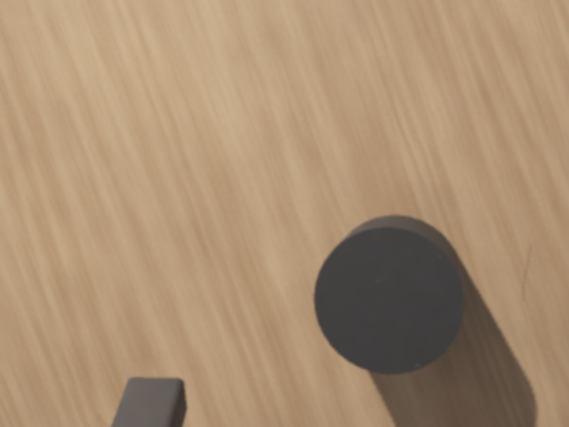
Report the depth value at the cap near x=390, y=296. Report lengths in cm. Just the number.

18.7

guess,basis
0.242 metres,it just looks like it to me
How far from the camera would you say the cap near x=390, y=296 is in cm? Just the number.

18.7

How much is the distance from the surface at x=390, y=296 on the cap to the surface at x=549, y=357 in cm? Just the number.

5.3

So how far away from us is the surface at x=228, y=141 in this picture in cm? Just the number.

21.6

